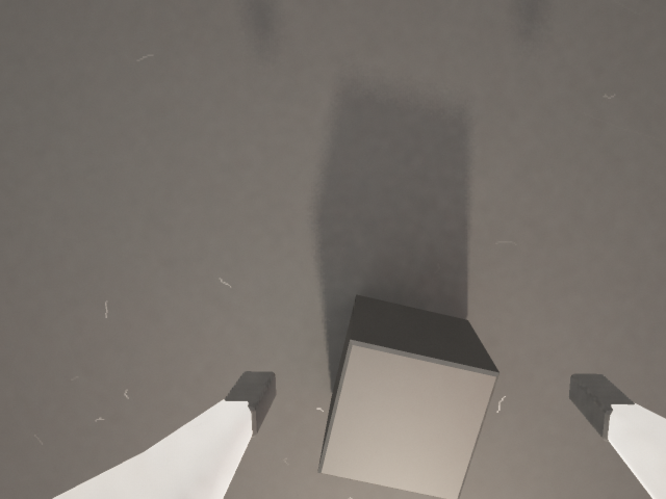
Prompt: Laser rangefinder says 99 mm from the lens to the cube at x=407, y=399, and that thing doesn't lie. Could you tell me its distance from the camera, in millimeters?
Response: 99 mm

